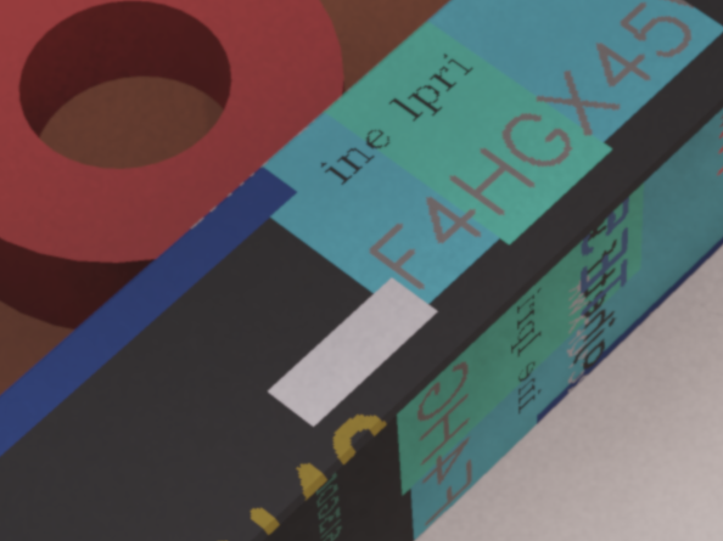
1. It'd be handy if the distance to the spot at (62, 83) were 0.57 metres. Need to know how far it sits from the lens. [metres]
0.567
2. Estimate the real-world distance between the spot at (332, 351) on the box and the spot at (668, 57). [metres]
0.069
